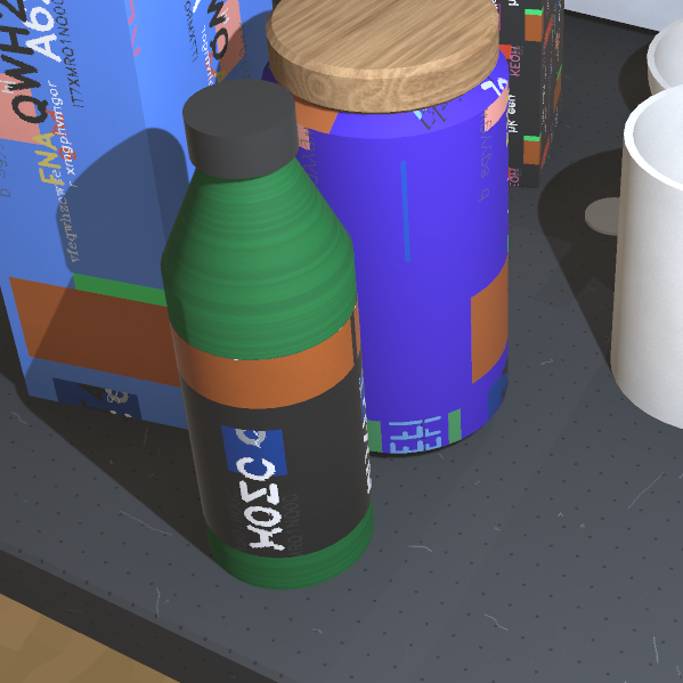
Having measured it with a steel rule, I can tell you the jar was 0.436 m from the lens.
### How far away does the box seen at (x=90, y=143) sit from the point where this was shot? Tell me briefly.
The camera is 0.455 m from the box seen at (x=90, y=143).

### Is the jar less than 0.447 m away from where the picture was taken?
Yes

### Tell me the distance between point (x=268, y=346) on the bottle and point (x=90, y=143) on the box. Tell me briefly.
Straight line: 0.099 m.

